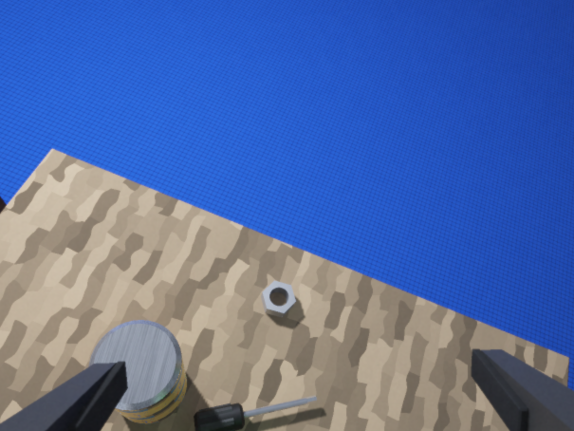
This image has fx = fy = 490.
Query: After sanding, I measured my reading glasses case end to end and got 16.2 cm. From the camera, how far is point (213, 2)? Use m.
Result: 1.708 m
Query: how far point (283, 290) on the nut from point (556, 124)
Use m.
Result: 1.57 m
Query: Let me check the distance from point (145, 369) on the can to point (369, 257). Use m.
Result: 1.029 m
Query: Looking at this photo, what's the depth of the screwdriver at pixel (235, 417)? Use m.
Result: 0.451 m
